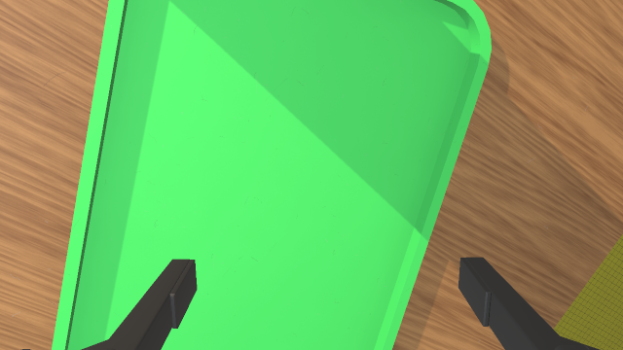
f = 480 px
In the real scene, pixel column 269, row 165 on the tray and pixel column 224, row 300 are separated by 74mm, point to point.
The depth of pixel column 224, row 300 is 242mm.
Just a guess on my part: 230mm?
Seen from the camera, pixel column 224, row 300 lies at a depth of 242mm.
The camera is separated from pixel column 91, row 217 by 216mm.
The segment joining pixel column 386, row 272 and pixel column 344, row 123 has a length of 87mm.
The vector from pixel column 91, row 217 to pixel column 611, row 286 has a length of 1263mm.
